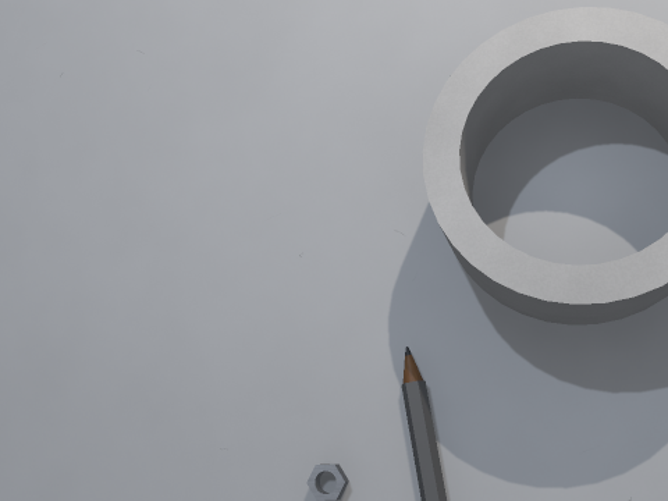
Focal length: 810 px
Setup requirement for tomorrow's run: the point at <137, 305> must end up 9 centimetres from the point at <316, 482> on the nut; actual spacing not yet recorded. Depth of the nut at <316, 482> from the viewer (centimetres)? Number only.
30.3

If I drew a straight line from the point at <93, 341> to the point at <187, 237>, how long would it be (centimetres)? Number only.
6

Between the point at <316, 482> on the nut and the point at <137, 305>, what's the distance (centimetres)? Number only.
10.8

